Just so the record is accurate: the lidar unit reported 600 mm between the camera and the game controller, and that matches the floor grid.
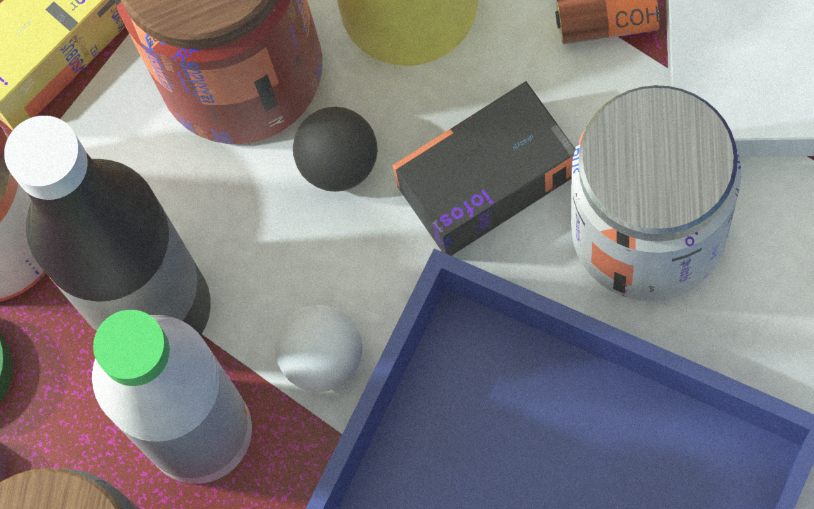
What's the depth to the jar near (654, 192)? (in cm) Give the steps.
Real size: about 7.6 cm
Endpoints: (572, 172), (733, 213)
Apparent size = sqrt((733 - 572)^2 + (213 - 172)^2) = 166 px
Focal length: about 2040 px
Depth = focal length * real size / apparent size = 2040 * 7.6 / 166 = 93.4 cm
